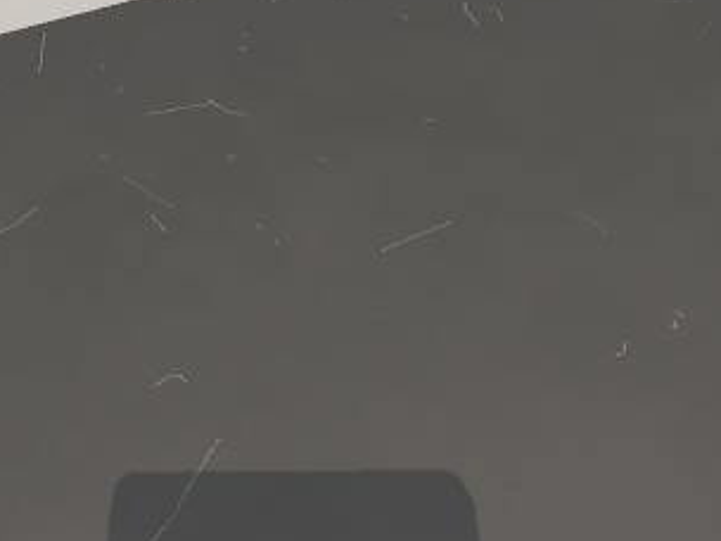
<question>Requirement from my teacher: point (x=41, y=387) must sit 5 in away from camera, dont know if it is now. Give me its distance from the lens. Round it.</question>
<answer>12 in</answer>
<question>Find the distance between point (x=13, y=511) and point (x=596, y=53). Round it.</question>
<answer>11 in</answer>
